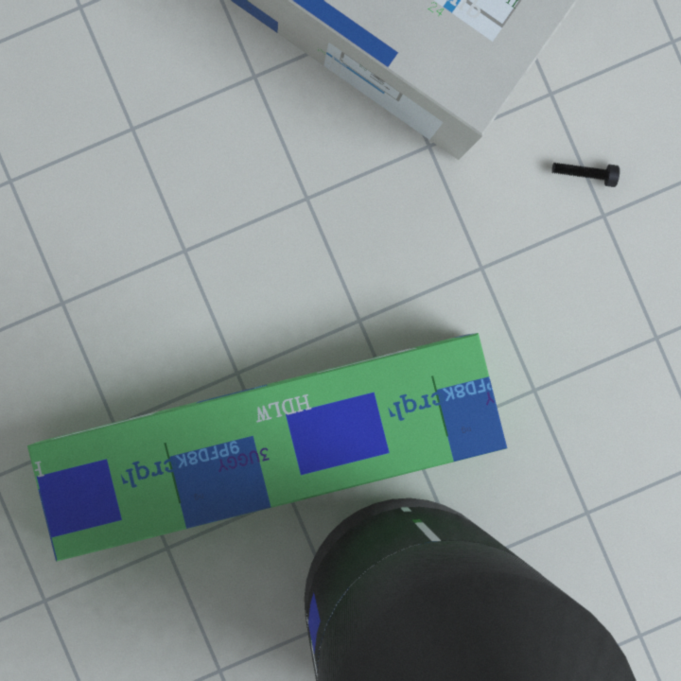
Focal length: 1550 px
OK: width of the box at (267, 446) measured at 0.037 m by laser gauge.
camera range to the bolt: 0.502 m
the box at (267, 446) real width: 0.037 m
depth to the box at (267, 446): 0.478 m
